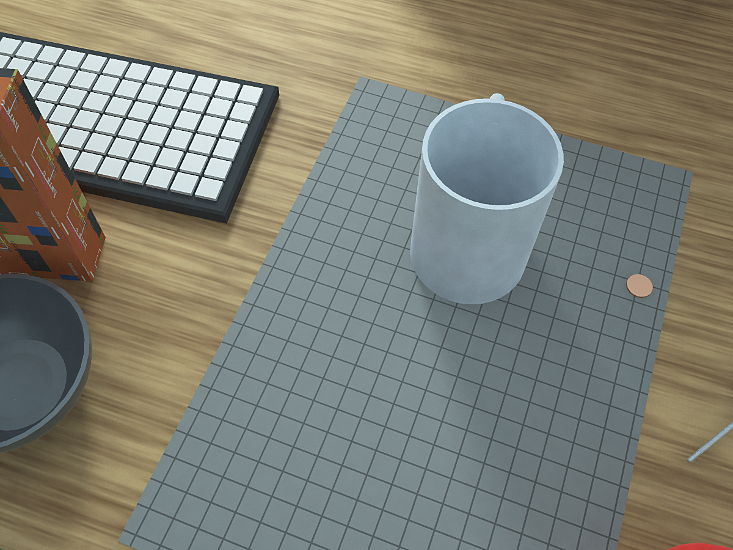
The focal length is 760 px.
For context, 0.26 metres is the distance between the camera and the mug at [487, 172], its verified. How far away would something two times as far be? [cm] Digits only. 52
